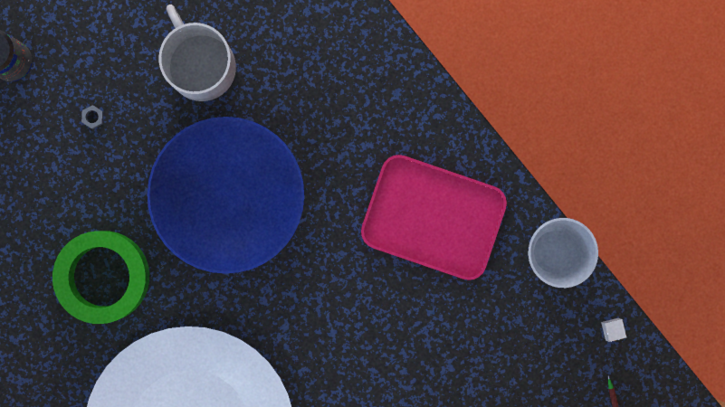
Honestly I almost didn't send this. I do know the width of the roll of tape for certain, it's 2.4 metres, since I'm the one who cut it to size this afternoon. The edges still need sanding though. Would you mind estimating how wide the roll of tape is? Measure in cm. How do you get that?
2.4 metres can't be right, so I'll go by the picture.
Depth: about 212.1 cm
Edges: (52, 277), (148, 277)
Apparent size = 148 - 52 = 96 px
Focal length: about 1710 px
True size = depth * apparent size / focal length = 212.1 * 96 / 1710 = 11.9 cm
